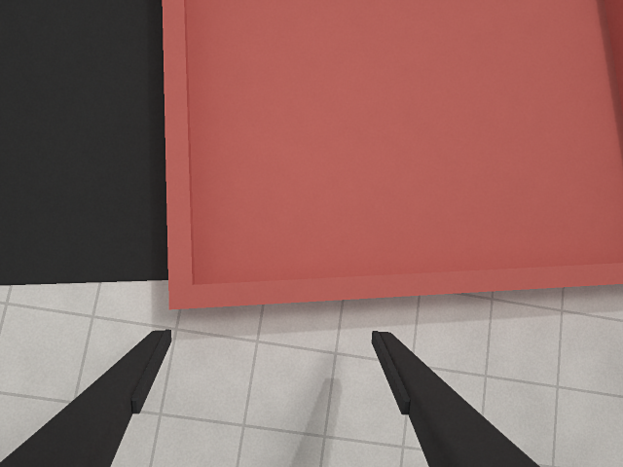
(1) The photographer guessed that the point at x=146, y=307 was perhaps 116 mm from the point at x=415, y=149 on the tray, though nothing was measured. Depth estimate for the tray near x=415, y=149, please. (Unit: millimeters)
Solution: approx. 189 mm
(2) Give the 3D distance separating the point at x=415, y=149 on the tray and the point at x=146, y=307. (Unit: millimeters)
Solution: approx. 119 mm
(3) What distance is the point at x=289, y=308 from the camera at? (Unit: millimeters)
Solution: approx. 175 mm
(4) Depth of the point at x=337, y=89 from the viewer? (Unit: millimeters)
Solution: approx. 187 mm
